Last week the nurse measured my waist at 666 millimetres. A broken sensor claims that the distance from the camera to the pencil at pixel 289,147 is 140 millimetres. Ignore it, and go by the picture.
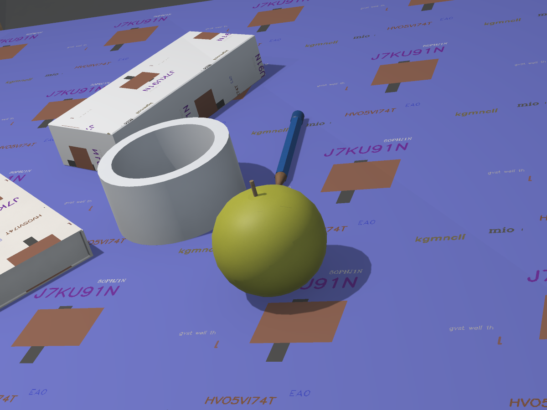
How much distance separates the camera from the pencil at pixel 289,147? Depth: 809 millimetres.
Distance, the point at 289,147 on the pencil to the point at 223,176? Looks like 80 millimetres.
